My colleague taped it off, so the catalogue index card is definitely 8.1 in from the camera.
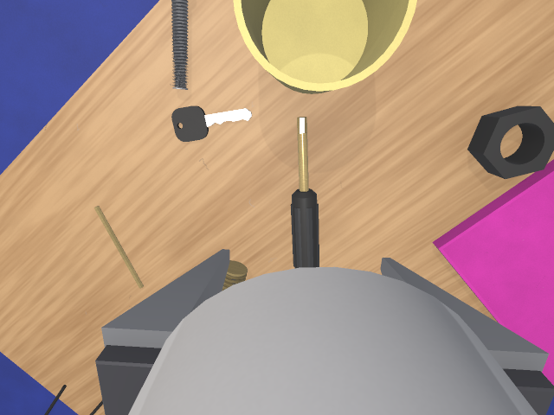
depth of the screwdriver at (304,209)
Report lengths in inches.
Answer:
8.7 in.
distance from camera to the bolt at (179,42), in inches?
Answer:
7.8 in.
